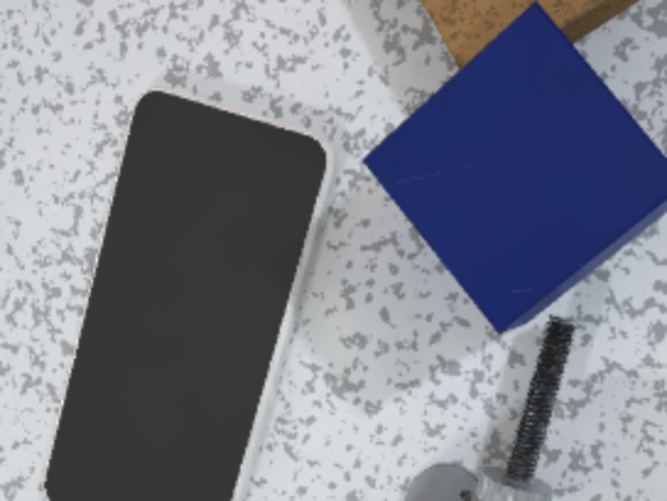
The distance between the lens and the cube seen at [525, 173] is 0.224 m.
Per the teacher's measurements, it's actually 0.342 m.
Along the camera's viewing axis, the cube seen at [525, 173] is 0.342 m out.
